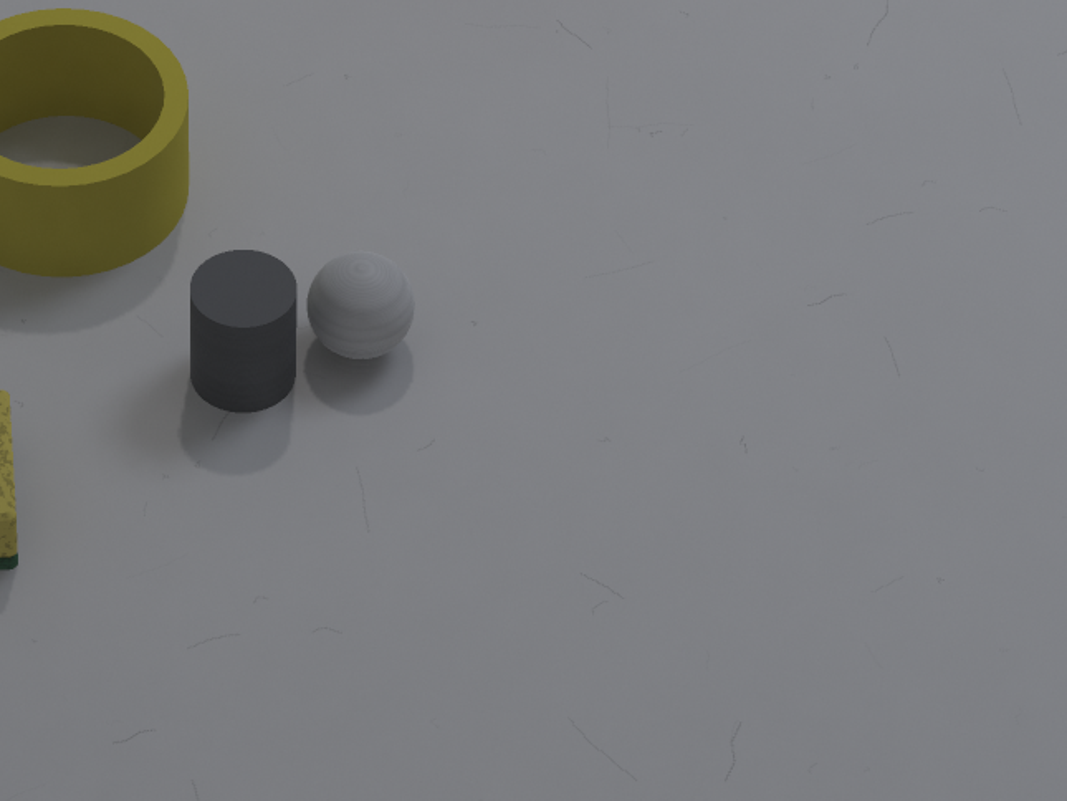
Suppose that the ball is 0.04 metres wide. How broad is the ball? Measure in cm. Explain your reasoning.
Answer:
Real size ≈ 4.0 cm, as given
Answer: 4.0 cm
